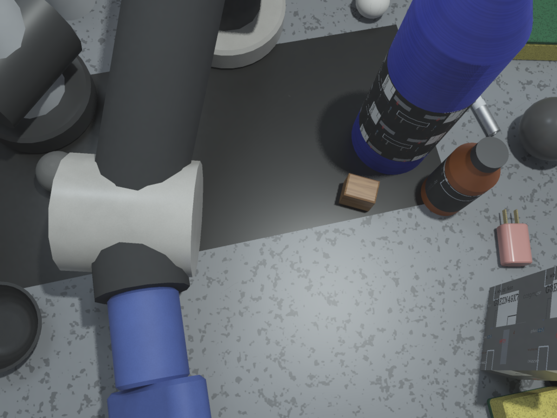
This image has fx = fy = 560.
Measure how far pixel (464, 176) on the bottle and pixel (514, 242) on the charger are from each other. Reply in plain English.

A straight line from pixel (464, 176) on the bottle to pixel (514, 242) on the charger would be 4.6in long.

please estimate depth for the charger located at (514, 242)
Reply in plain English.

Seen from the camera, the charger located at (514, 242) lies at a depth of 22.9in.

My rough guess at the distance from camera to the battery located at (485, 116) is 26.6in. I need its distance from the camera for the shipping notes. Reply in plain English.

The camera sees the battery located at (485, 116) at a depth of 24.9in.

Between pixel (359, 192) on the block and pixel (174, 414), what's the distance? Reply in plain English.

Between pixel (359, 192) on the block and pixel (174, 414), the distance is 11.2in.

